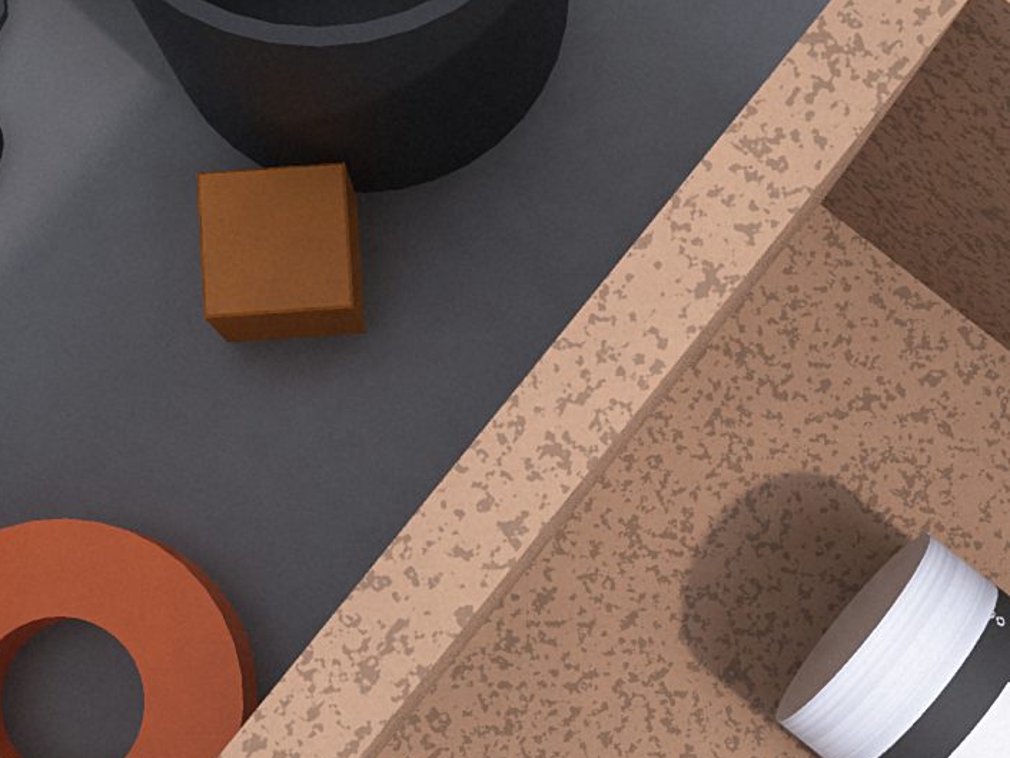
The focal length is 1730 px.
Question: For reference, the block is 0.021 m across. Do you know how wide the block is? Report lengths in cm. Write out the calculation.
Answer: Physical size ≈ 2.1 cm (from the question)
So the width is 2.1 cm.
